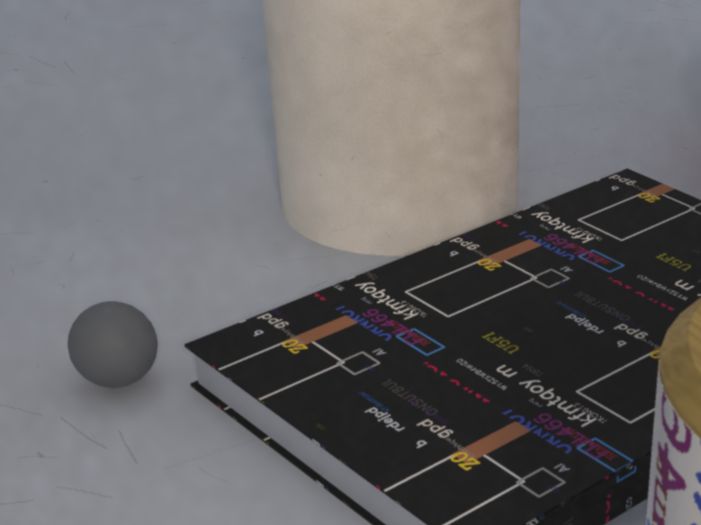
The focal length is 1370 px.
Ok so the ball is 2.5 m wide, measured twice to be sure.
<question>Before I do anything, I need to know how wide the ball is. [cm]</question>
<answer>It looks closer to 2.5 centimetres, so I'd double-check that 2.5 m.</answer>
